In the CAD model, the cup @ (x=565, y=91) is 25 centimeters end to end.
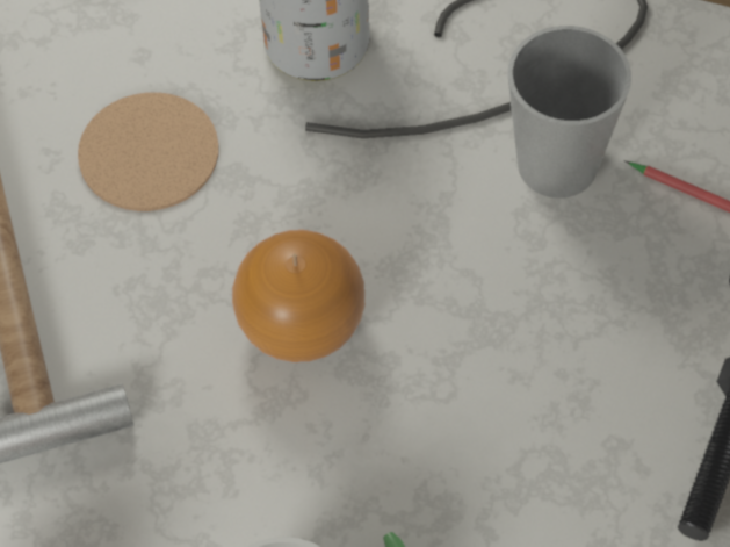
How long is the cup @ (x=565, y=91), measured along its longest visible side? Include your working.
Real span ≈ 25.0 cm (given)
There's nothing to calculate: the length is 25.0 cm.
